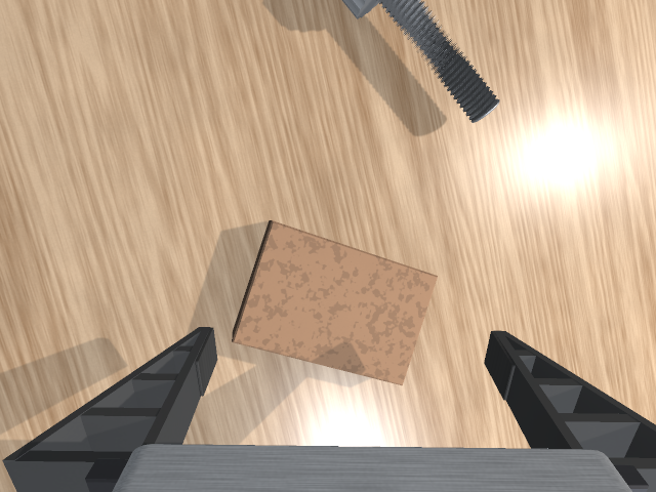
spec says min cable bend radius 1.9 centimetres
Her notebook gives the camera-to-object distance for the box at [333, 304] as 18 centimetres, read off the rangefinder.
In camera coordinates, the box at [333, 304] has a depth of 18 centimetres.
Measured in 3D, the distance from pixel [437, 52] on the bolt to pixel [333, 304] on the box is 13 centimetres.
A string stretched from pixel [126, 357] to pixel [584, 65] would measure 29 centimetres.
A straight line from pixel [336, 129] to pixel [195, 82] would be 7 centimetres long.
